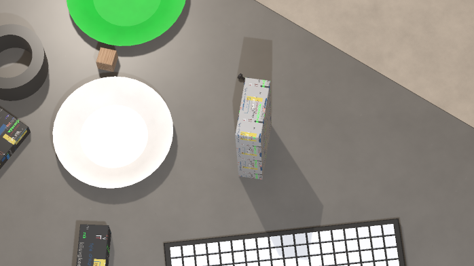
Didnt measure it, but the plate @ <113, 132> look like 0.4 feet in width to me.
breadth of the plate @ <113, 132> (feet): 0.6
